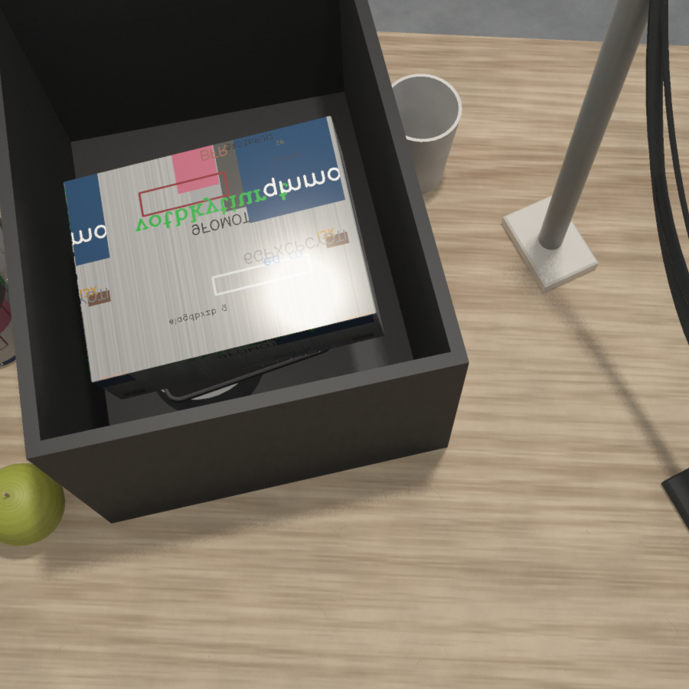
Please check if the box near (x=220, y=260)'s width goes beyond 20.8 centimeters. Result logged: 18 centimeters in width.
no
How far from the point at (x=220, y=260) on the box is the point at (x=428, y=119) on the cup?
about 25.3 centimeters
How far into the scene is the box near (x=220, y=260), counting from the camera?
about 60.9 centimeters
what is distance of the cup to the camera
about 78.1 centimeters
